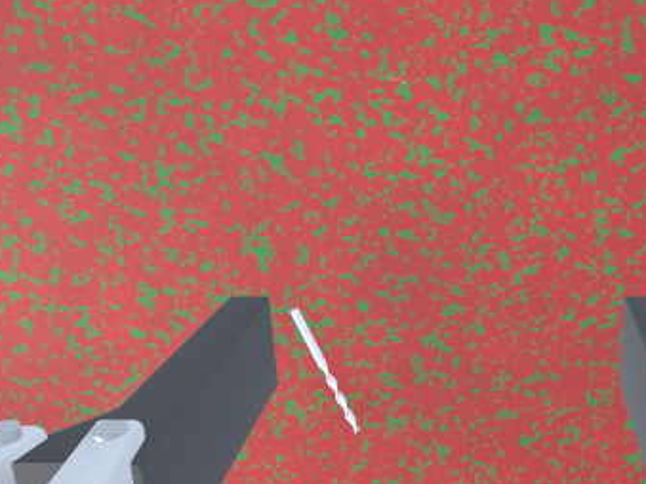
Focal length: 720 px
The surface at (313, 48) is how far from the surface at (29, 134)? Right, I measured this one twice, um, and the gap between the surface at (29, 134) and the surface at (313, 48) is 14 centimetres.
14 centimetres

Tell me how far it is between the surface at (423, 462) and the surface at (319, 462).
5.8 centimetres

